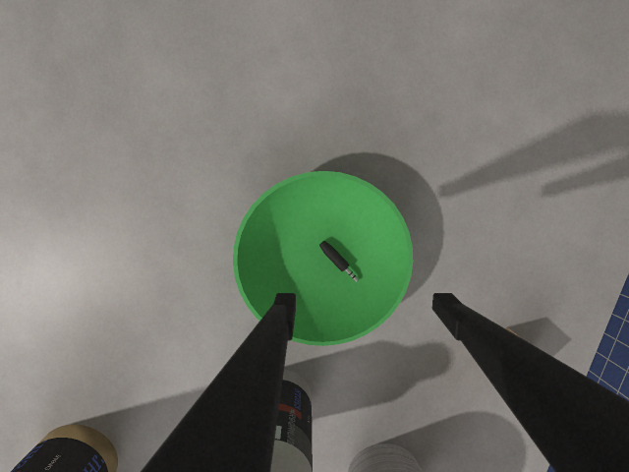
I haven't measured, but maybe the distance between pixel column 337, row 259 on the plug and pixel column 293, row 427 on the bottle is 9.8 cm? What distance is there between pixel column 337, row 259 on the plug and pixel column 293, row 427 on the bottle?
roughly 11.8 cm

